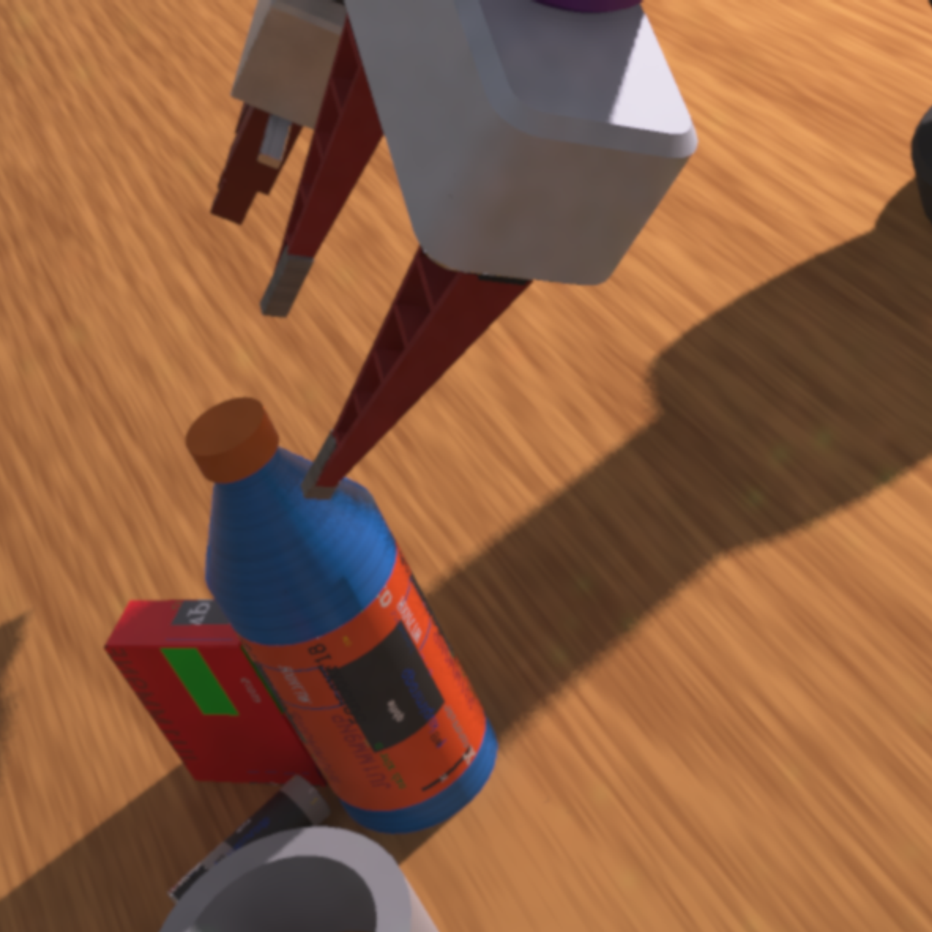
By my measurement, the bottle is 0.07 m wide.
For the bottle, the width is 0.07 m.
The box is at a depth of 0.76 m.
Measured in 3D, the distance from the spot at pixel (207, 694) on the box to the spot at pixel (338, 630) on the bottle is 0.11 m.
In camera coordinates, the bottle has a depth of 0.67 m.
